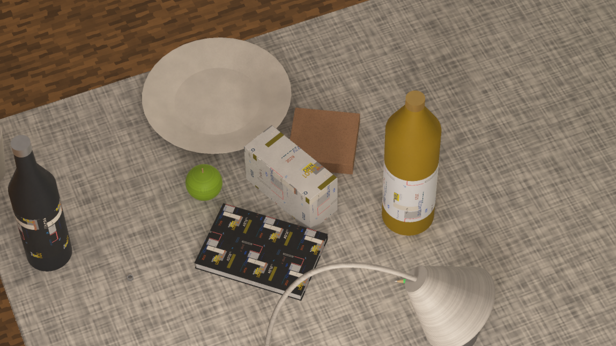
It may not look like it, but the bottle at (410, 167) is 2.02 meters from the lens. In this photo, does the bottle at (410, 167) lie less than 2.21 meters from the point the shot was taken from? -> Yes
